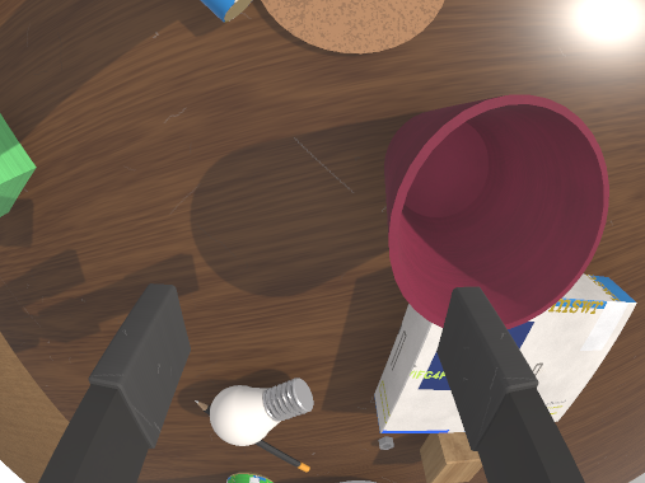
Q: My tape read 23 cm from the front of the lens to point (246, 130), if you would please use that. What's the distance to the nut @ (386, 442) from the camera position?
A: 37.2 cm
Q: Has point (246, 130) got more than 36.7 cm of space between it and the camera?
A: No
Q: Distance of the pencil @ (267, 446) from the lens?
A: 37.7 cm
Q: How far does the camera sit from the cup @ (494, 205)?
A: 22.8 cm
